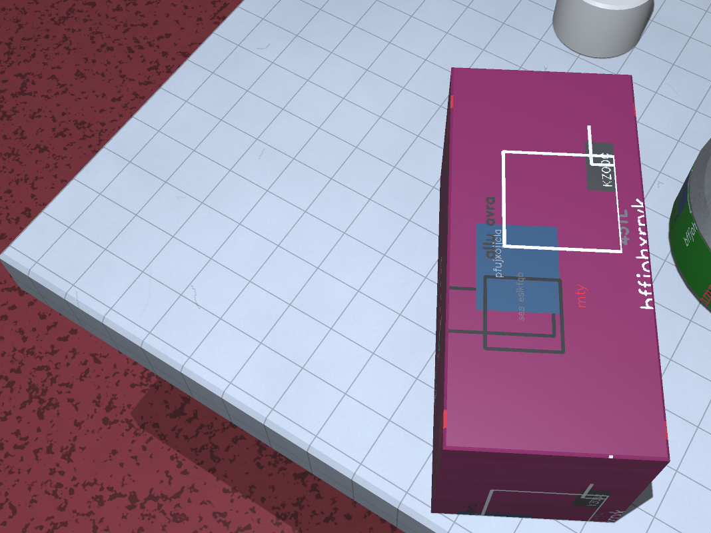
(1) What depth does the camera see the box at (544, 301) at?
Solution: That's 26.7 cm.
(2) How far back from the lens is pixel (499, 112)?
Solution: Approximately 30 cm.
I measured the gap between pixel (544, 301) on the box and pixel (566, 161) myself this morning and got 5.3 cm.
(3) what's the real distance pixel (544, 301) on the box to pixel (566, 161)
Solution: I get 5.3 cm.
